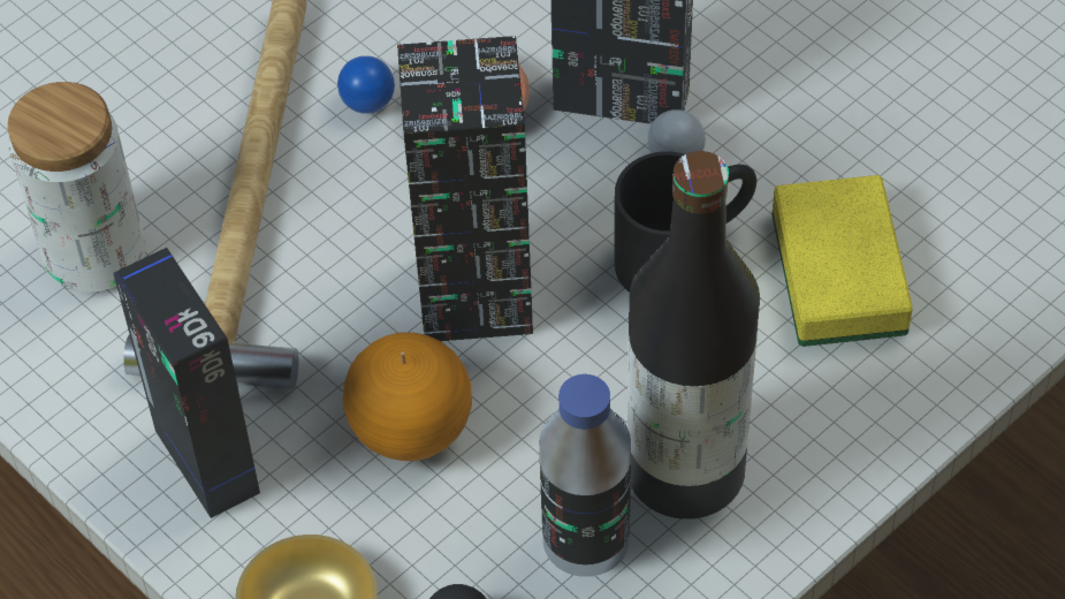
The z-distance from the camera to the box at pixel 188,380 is 1.54 meters.
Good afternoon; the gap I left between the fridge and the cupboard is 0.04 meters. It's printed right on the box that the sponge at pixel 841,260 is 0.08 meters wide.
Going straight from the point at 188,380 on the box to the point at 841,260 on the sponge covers 0.47 meters.
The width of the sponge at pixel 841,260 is 0.08 meters.
